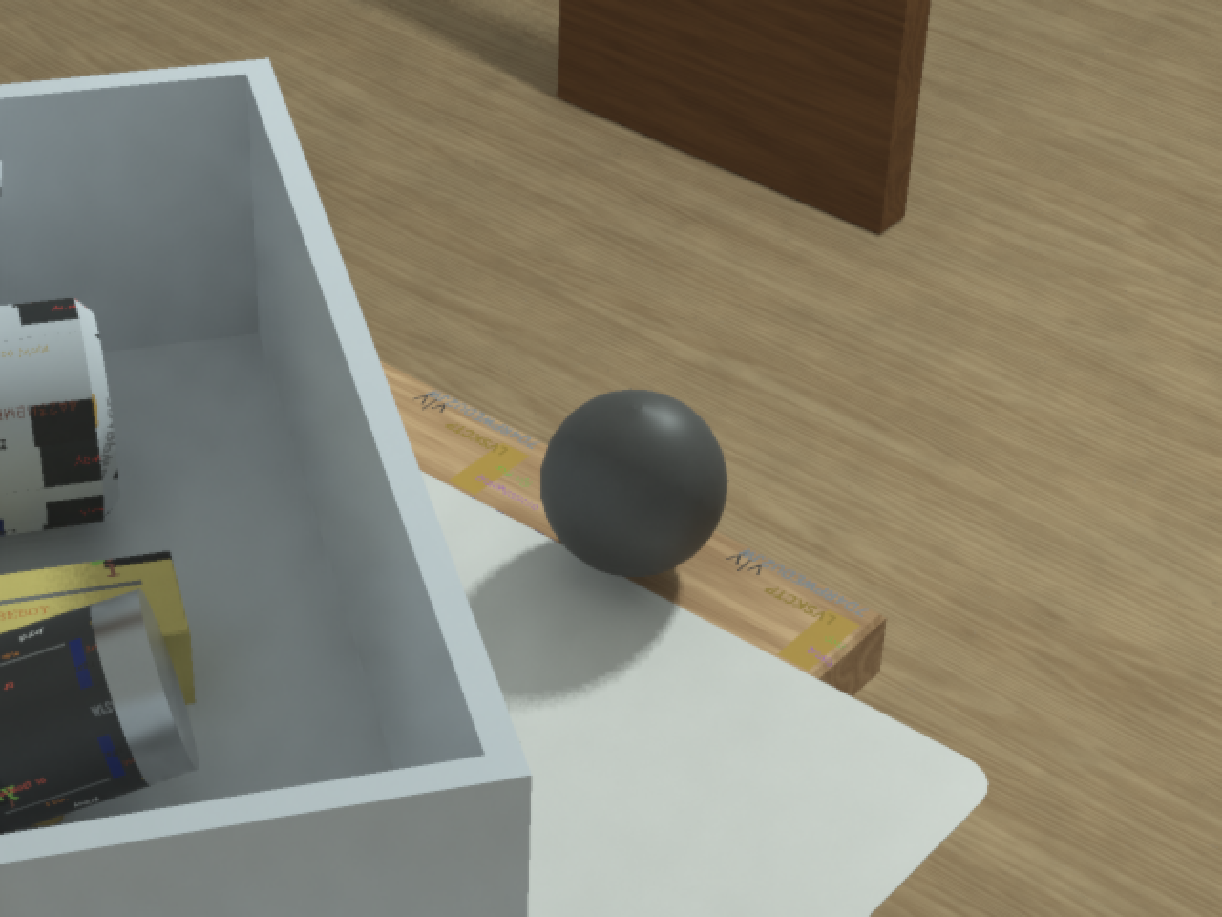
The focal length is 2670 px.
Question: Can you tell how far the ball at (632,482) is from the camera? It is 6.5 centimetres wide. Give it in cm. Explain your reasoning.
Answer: True span = 6.5 cm (as stated)
Endpoints: (541, 483), (726, 483)
Span in pixels = 726 - 541 = 185 px
Depth = focal length * true span / span in pixels = 2670 * 6.5 / 185 = 93.8 cm
